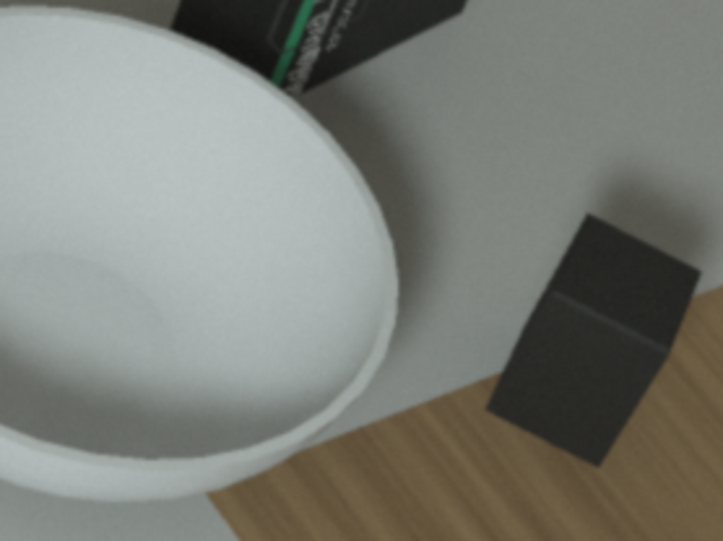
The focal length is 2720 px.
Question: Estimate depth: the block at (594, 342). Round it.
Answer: About 26 inches from the camera.

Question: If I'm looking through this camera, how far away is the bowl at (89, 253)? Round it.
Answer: Around 27 inches.

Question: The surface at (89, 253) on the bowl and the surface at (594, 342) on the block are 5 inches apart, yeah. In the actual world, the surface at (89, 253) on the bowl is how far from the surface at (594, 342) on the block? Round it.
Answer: 5 inches

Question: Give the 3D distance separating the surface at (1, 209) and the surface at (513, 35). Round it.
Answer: Straight line: 7 inches.

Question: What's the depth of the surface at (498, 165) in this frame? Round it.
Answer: 30 inches from the camera.

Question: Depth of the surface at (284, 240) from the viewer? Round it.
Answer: Depth: 27 inches.

